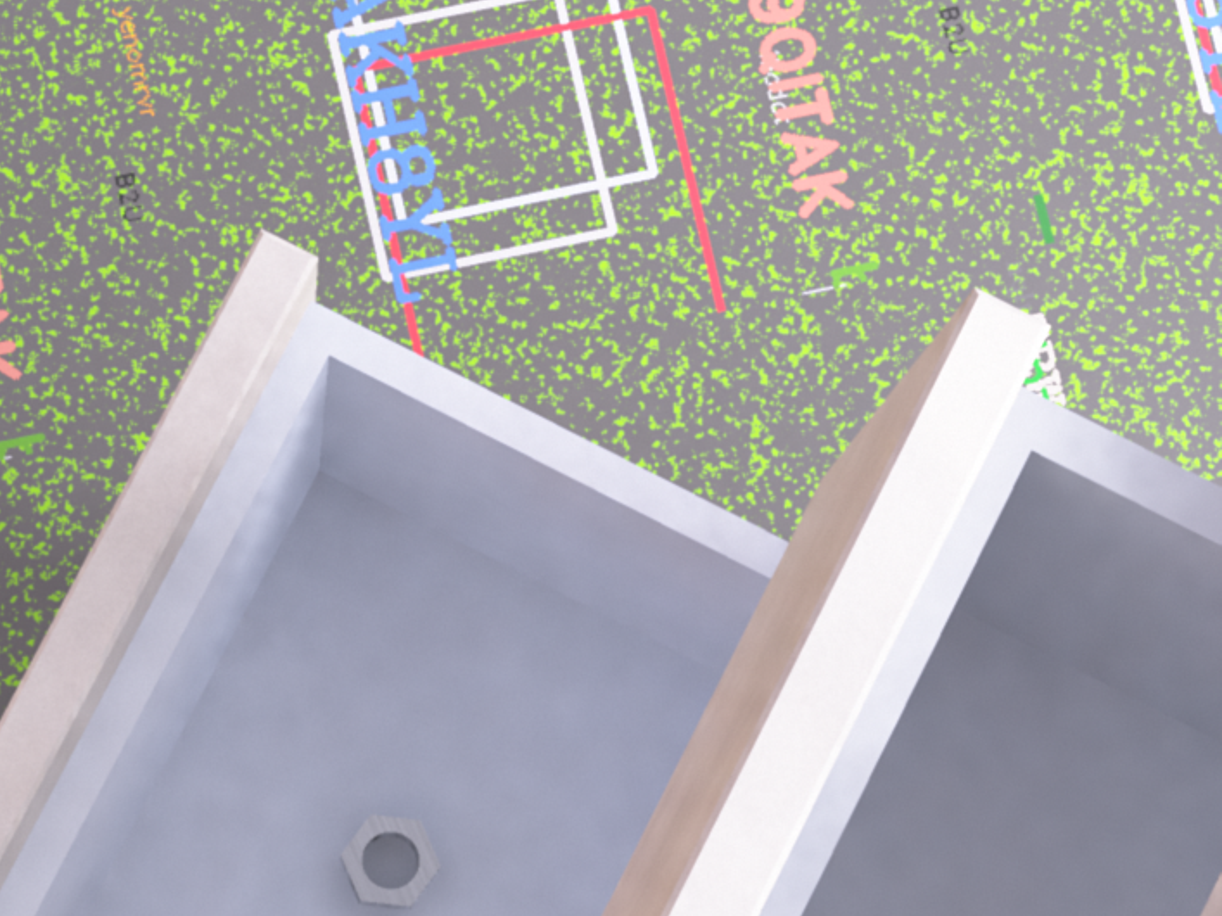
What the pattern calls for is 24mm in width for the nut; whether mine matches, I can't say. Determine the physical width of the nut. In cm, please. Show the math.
Distance ≈ 72.3 cm
Opposite edges: (354, 835), (424, 887)
Size in pixels = √((424 - 354)² + (887 - 835)²) = 87 px
Focal length ≈ 3280 px
Actual size = distance · size in pixels / focal length = 72.3 · 87 / 3280 = 1.9 cm
